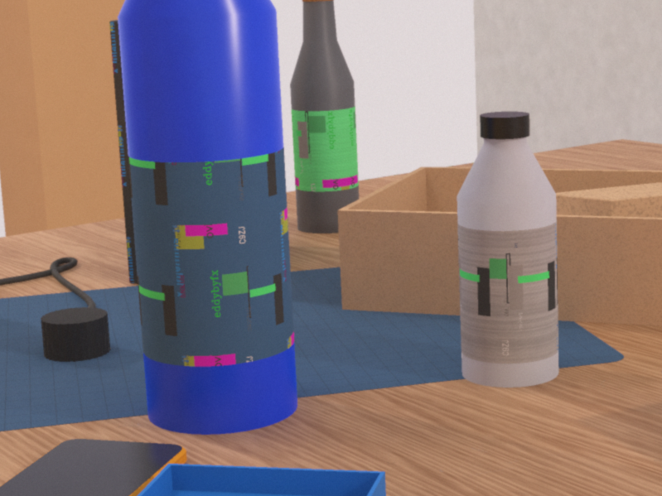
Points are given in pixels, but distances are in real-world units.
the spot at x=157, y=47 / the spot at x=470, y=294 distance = 244 millimeters
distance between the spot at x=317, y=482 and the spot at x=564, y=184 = 550 millimeters
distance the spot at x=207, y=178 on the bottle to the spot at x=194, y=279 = 57 millimeters
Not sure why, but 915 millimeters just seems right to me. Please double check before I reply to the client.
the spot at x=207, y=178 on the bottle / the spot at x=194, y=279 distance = 57 millimeters
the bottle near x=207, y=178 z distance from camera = 793 millimeters
